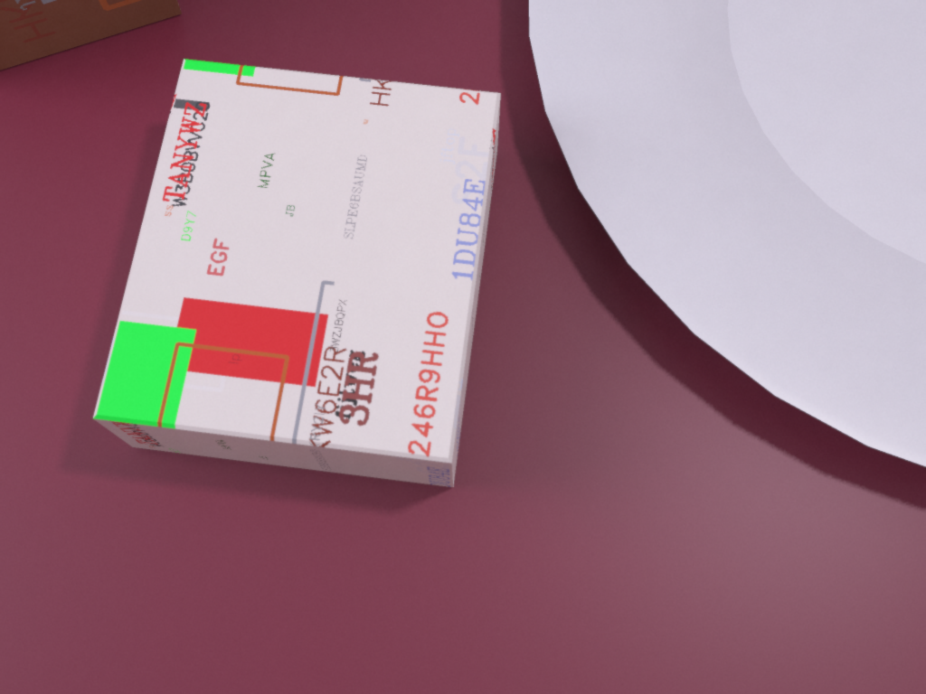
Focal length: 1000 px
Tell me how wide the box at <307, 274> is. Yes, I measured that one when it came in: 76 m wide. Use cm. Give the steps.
76 m can't be right, so I'll go by the picture.
Distance from the camera ≈ 22.0 cm
Endpoints: (136, 246), (479, 291)
Size in pixels = sqrt((479 - 136)^2 + (291 - 246)^2) = 346 px
Real size = distance from the camera * size in pixels / focal length = 22.0 * 346 / 1000 = 7.6 cm
